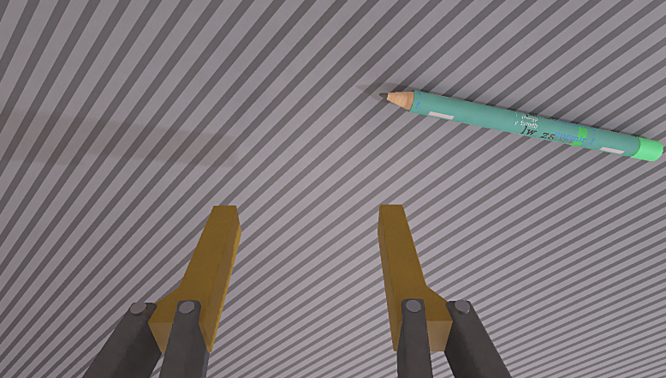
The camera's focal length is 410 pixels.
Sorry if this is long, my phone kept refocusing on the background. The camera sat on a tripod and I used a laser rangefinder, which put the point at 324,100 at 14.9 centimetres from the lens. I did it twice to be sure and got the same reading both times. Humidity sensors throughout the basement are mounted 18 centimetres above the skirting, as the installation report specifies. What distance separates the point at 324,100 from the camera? 14.9 centimetres
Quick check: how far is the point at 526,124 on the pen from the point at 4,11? 17.8 centimetres
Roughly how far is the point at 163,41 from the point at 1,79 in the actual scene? 6.3 centimetres
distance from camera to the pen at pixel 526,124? 14.5 centimetres
